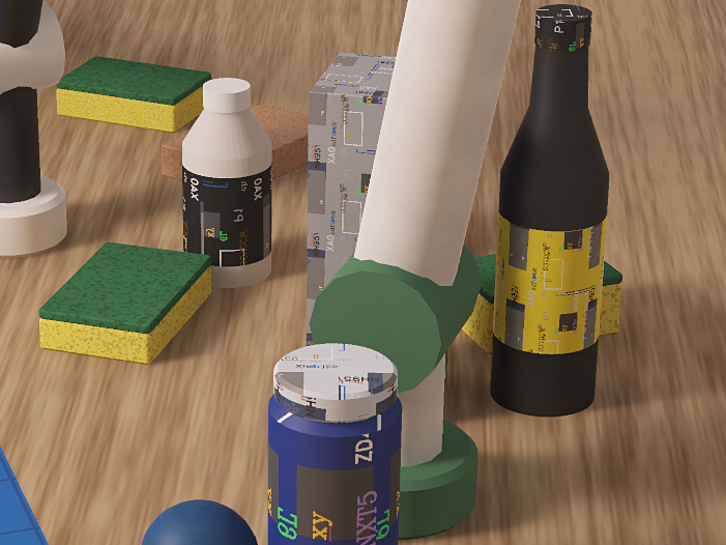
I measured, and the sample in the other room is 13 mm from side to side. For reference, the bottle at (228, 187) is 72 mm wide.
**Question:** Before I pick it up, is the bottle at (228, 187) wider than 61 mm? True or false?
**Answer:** True

